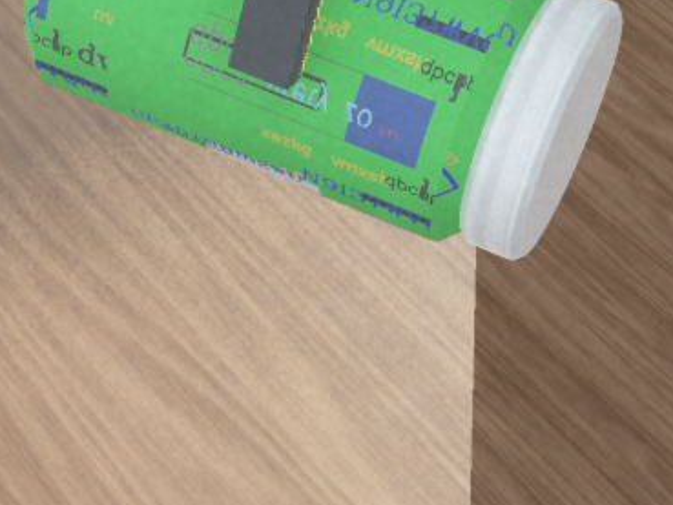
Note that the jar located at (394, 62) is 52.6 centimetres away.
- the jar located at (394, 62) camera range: 52.6 centimetres
